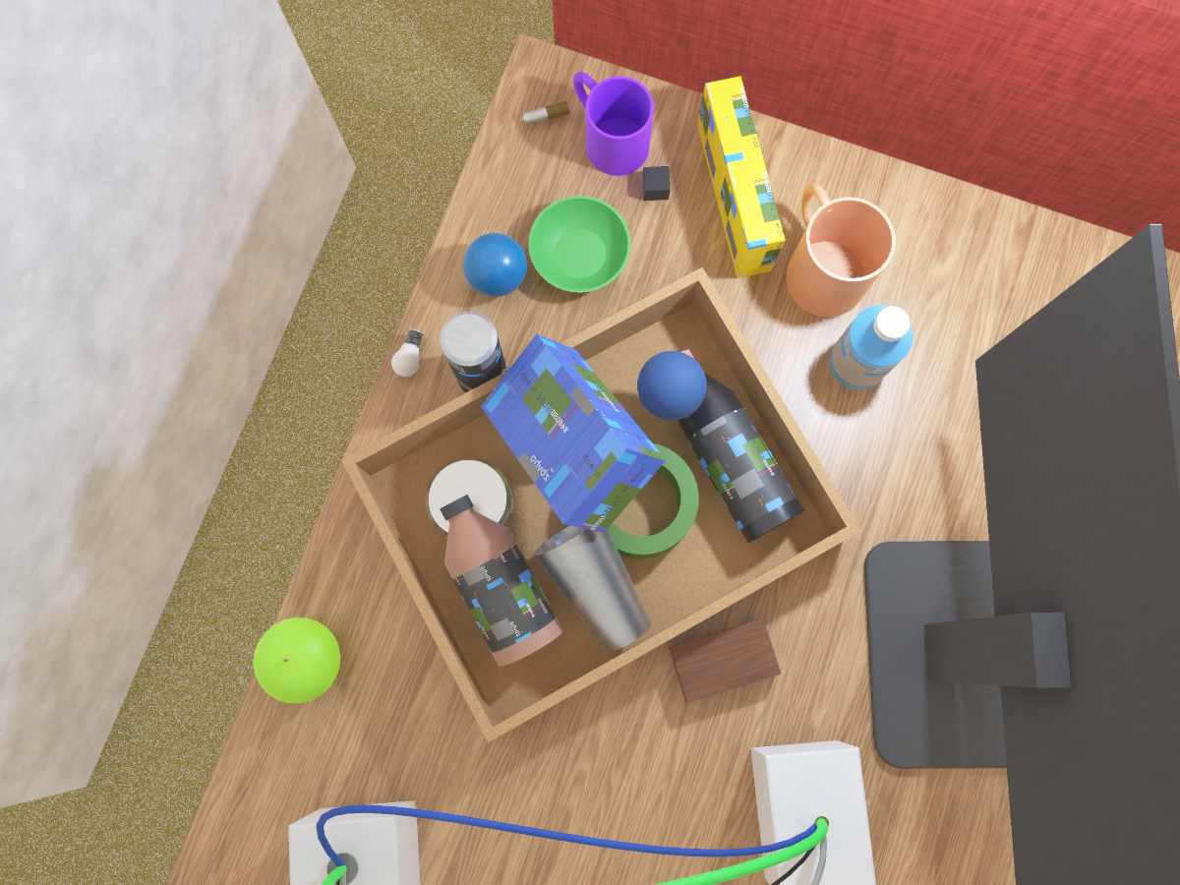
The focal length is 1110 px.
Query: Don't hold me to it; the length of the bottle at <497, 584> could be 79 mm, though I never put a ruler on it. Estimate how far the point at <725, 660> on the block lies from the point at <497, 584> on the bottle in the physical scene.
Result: 236 mm.
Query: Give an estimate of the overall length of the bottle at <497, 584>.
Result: 158 mm.
